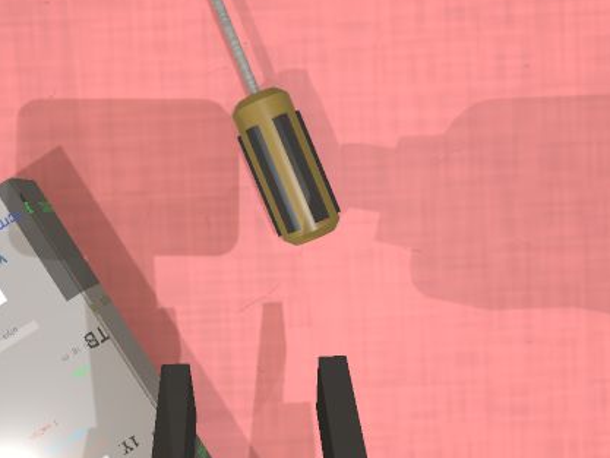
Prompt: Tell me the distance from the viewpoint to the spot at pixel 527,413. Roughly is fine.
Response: 9 inches.

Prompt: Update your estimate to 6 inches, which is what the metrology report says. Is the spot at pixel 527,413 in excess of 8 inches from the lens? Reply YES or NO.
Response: NO.

